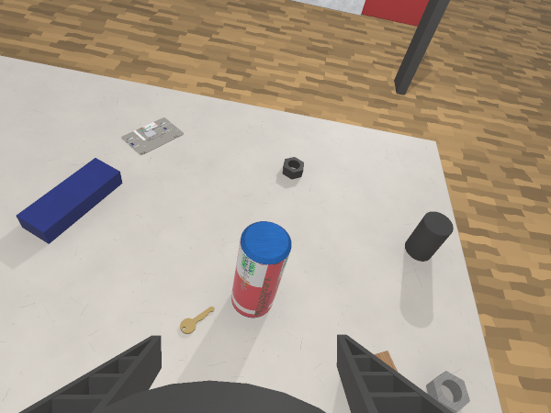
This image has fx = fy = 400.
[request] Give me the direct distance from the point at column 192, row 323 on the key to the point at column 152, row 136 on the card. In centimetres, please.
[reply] around 33.5 cm
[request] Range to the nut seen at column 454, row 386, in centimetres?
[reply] around 46.8 cm
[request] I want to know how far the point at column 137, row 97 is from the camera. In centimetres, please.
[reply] around 72.5 cm
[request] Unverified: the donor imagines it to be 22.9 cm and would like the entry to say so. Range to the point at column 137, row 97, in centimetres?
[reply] around 72.5 cm
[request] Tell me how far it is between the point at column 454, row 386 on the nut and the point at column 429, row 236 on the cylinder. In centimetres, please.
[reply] around 18.9 cm
